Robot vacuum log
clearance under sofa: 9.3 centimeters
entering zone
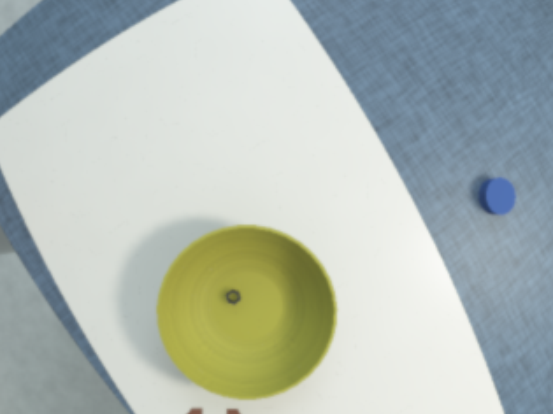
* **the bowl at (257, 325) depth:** 39.2 centimeters
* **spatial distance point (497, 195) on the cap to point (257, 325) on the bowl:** 27.6 centimeters
